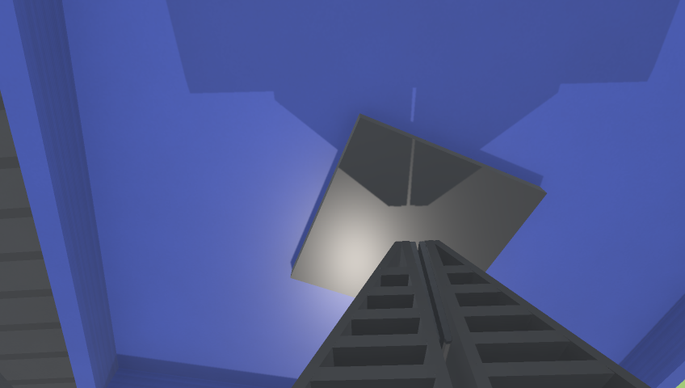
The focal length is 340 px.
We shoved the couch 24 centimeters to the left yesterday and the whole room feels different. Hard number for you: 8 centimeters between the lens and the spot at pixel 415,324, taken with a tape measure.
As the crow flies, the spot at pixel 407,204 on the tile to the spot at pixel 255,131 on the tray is 6 centimeters.
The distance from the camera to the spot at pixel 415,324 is 8 centimeters.
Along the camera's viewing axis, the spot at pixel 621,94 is 10 centimeters out.
